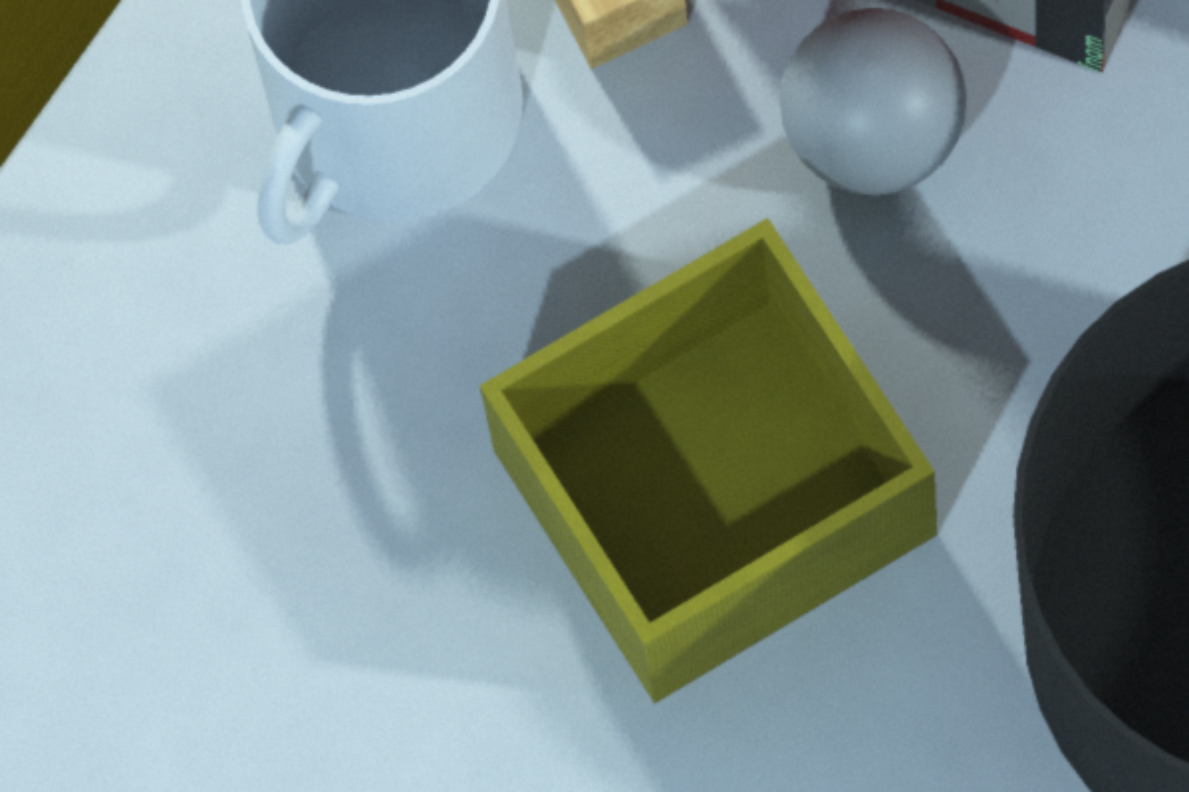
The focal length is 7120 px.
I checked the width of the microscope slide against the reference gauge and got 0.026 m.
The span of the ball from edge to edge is 0.07 m.
